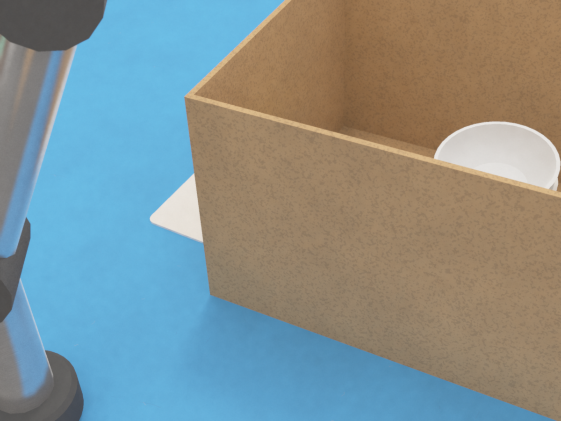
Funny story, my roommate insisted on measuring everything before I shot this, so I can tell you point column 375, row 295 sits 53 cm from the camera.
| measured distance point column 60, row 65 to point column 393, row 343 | 29.2 cm. |
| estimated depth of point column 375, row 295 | 53 cm. |
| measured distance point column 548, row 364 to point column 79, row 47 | 59.7 cm. |
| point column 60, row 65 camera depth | 36.2 cm. |
